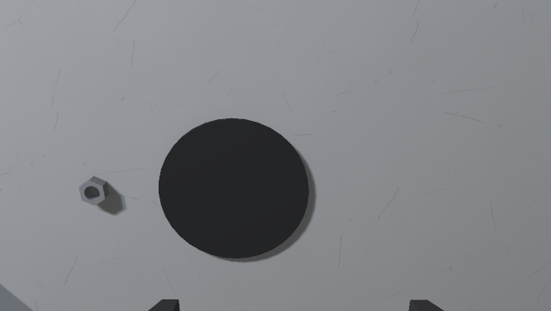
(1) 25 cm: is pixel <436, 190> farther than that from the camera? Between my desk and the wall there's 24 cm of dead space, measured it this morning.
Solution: yes
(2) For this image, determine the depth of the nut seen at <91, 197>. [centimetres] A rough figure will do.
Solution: Roughly 31 cm.
